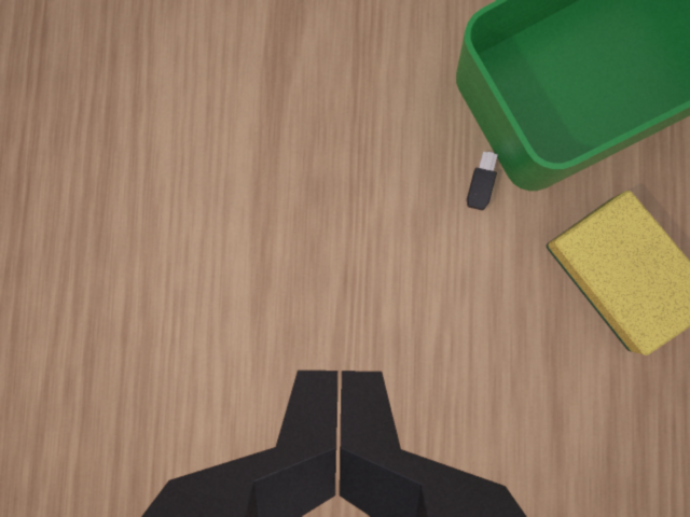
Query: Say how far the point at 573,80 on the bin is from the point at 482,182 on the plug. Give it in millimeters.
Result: About 116mm
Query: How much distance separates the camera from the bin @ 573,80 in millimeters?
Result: About 398mm
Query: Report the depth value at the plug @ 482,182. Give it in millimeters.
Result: About 392mm
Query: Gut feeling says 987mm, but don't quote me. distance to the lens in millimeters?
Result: About 392mm
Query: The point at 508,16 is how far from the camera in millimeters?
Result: About 371mm
